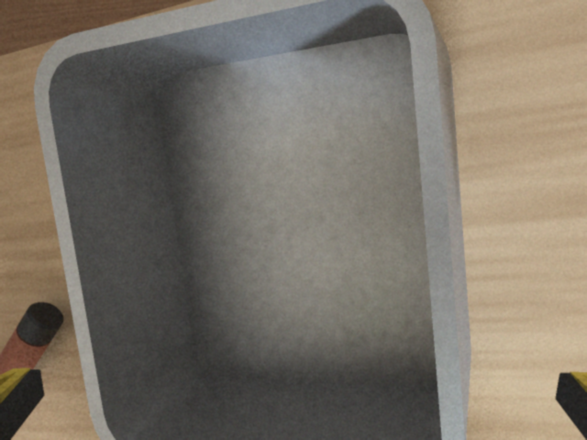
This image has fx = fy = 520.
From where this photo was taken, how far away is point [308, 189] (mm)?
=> 160 millimetres from the camera.
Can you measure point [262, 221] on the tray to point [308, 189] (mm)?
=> The distance is about 19 millimetres.
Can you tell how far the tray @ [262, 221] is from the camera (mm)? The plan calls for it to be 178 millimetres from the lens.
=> I'd say 167 millimetres.
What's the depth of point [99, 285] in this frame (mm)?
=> Close to 142 millimetres.
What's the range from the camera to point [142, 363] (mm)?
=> Close to 158 millimetres.
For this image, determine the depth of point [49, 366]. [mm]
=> Looks like 214 millimetres.
